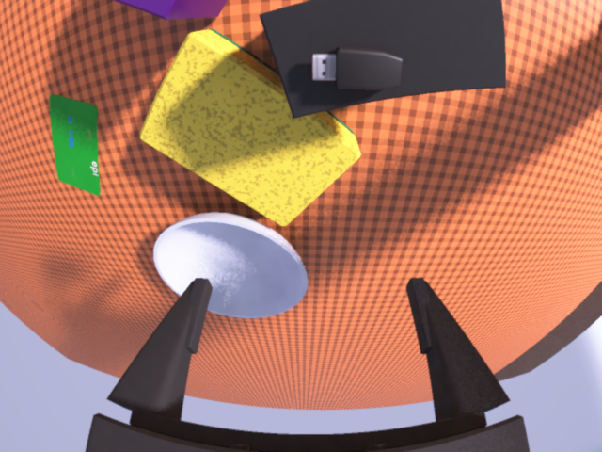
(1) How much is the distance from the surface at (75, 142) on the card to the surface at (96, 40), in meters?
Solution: 0.085 meters
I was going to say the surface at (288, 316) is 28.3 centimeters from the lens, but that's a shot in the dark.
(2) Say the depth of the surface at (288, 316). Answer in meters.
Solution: 0.307 meters
